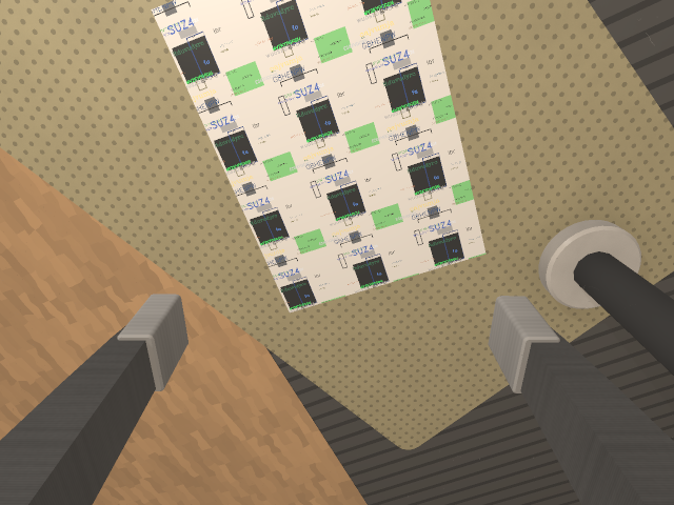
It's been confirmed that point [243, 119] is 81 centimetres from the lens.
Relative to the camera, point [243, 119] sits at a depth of 81 centimetres.
